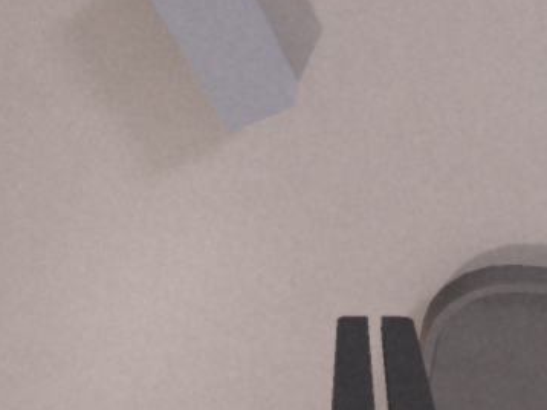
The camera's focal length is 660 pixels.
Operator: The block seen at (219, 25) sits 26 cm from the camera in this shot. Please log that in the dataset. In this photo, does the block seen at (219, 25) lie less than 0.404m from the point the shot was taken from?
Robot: yes
